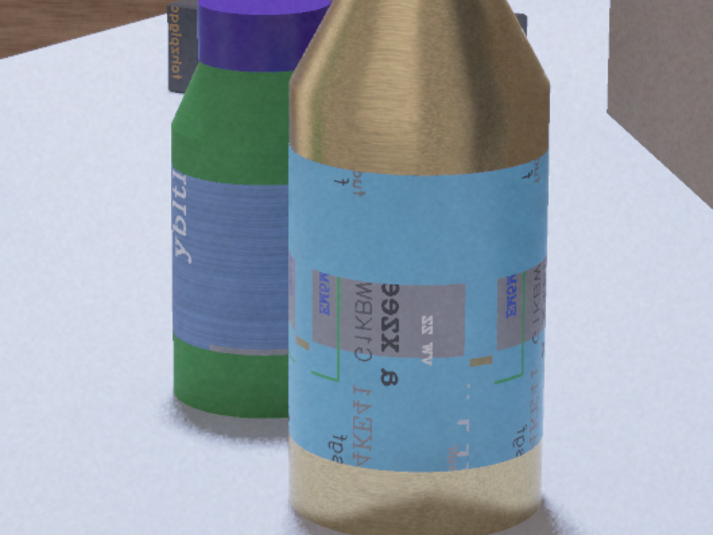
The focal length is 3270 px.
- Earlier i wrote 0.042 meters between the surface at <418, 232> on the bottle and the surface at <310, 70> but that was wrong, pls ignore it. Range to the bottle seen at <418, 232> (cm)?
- ~65 centimetres
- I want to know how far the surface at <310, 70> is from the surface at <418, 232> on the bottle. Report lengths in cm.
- ~4 centimetres
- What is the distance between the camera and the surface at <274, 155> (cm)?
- ~72.5 centimetres
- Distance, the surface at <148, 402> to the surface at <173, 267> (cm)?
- ~3.2 centimetres
